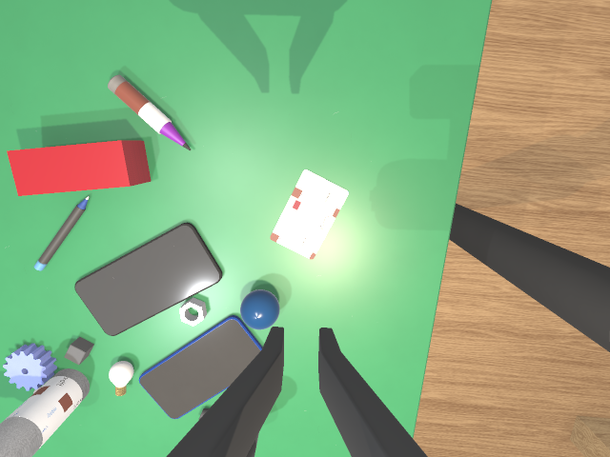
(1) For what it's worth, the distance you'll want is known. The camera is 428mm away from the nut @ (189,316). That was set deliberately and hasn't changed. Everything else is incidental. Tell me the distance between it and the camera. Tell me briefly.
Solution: Measured from the camera, the nut @ (189,316) is 428mm away.
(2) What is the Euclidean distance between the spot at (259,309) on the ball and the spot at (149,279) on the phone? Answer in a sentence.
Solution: The straight-line distance between the spot at (259,309) on the ball and the spot at (149,279) on the phone is 133mm.
